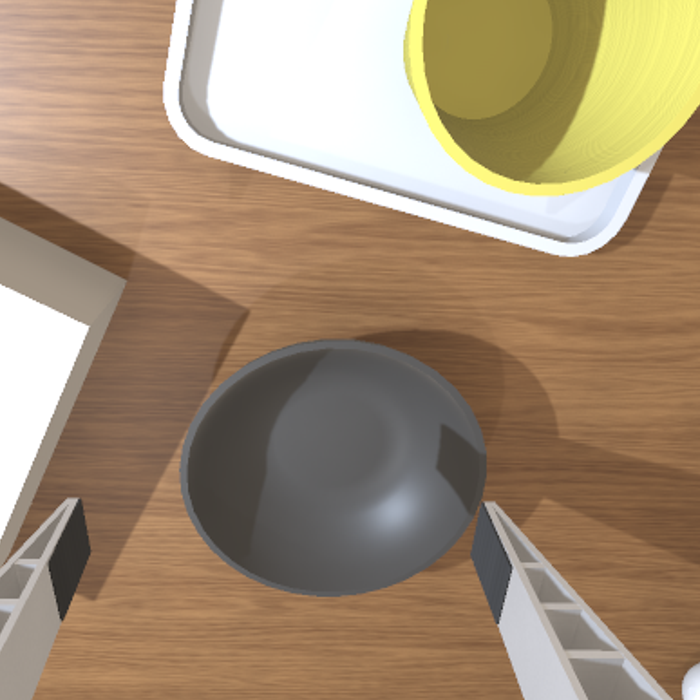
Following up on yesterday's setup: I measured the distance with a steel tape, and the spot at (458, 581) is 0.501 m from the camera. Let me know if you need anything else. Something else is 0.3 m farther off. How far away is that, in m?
0.801
